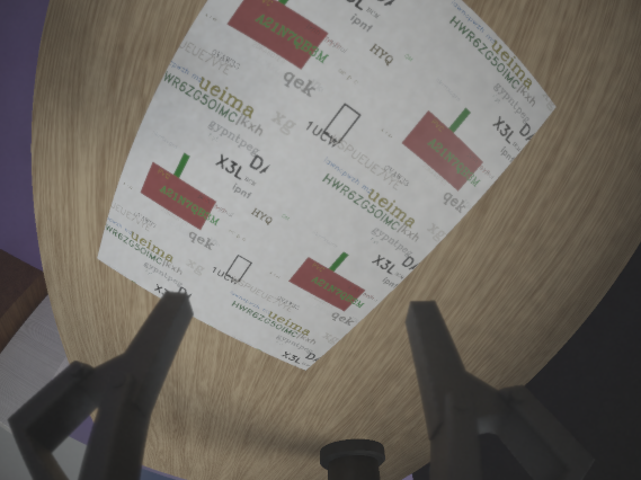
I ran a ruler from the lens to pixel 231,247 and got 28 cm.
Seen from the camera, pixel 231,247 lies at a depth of 28 cm.
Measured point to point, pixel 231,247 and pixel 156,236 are 7.5 cm apart.
